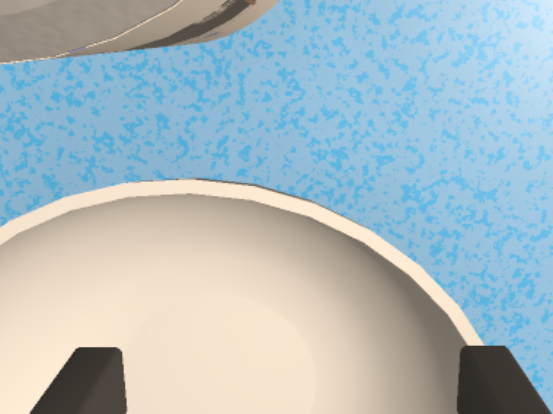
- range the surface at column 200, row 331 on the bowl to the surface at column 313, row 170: 59 mm
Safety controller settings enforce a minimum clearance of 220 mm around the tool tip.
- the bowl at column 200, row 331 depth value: 179 mm
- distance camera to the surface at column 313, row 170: 168 mm
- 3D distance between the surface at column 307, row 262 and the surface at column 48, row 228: 67 mm
